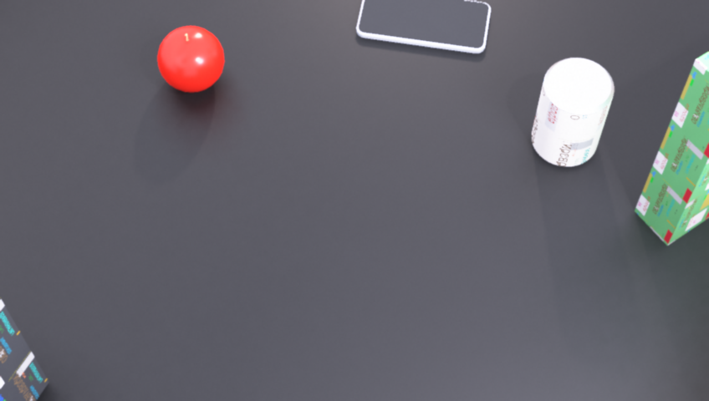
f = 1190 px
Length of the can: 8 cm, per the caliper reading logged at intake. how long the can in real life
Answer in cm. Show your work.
True size ≈ 8.0 cm, as given
Answer: 8.0 cm
